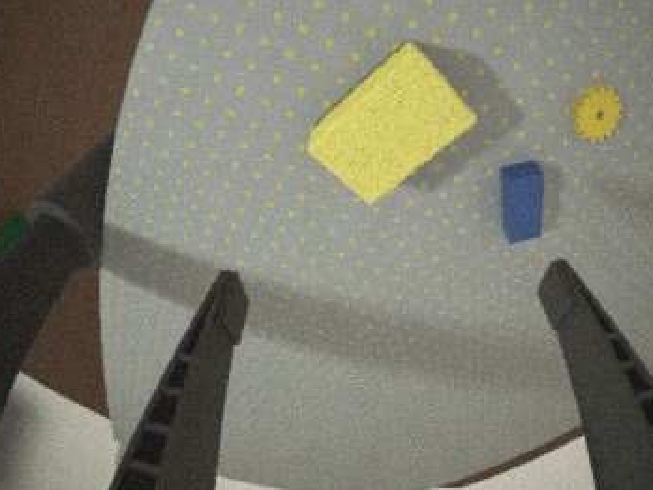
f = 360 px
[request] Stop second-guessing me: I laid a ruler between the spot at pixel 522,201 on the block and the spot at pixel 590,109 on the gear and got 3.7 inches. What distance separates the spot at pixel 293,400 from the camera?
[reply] 21.7 inches.
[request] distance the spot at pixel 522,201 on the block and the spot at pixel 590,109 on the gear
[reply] 3.7 inches
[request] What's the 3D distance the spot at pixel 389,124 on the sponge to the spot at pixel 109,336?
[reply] It comes to 20.1 inches.
